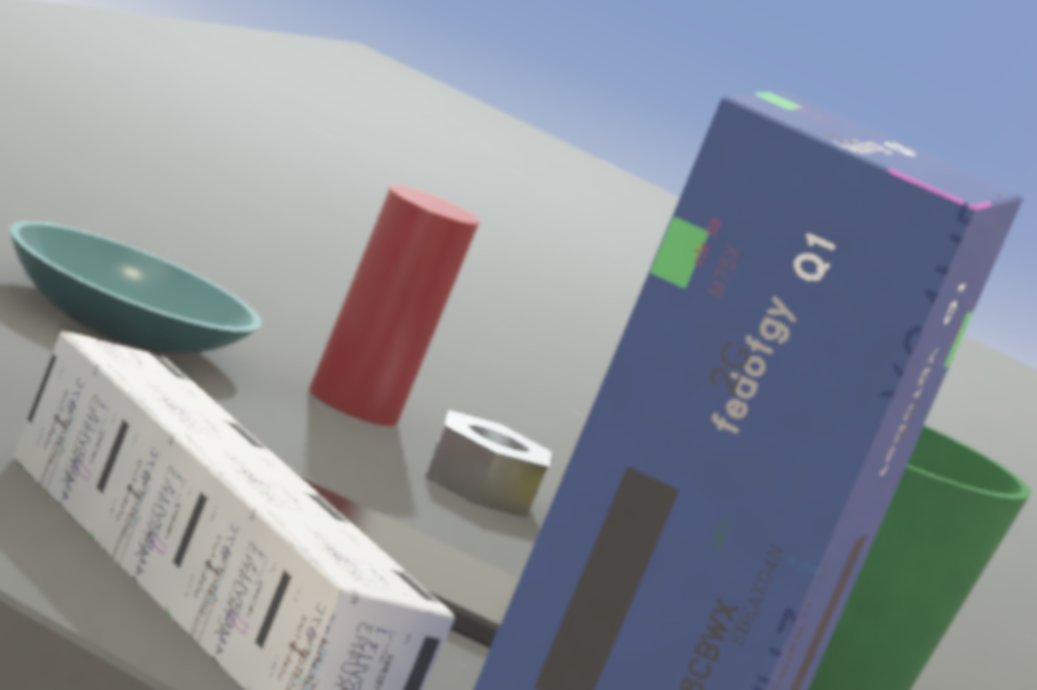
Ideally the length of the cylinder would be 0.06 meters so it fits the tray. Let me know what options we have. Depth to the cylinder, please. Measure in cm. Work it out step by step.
Real size ~ 8.4 cm
Endpoints: (349, 415), (437, 197)
Size in pixels = sqrt((437 - 349)**2 + (415 - 197)**2) = 235 px
Focal length ~ 4470 px
Depth = focal length * real size / size in pixels = 4470 * 8.4 / 235 = 159.8 cm
